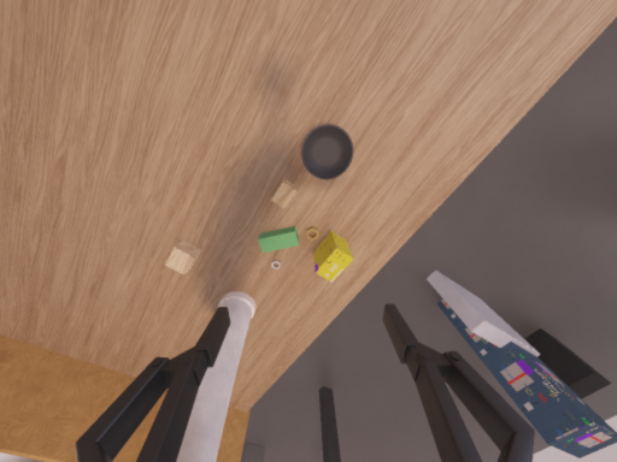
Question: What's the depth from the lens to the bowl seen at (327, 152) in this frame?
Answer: Roughly 0.396m.

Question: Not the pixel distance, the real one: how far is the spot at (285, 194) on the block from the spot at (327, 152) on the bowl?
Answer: Roughly 0.11m.

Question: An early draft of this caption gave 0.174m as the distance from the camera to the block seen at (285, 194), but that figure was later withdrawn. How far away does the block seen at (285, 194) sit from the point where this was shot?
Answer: Roughly 0.4m.

